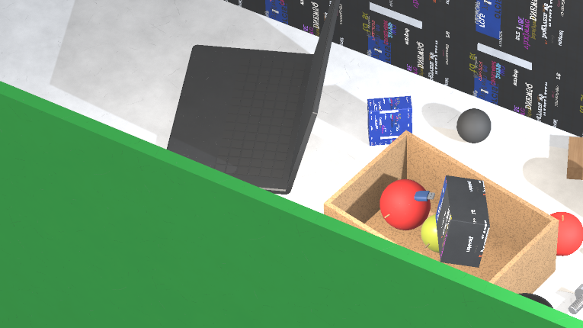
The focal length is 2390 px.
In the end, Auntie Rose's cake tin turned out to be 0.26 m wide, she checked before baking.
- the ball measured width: 0.06 m
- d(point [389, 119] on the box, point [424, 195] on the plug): 0.2 m
